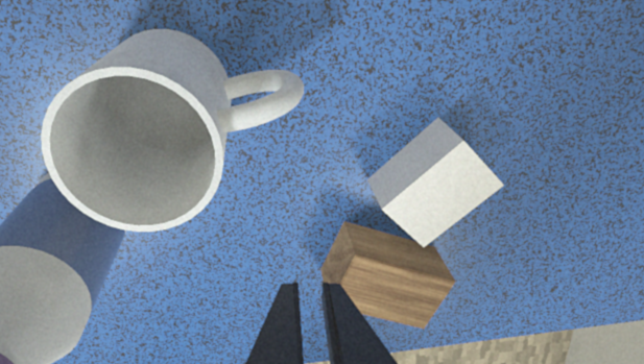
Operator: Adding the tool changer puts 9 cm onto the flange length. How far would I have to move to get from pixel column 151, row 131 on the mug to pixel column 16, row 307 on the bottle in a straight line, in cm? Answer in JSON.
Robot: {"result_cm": 11.6}
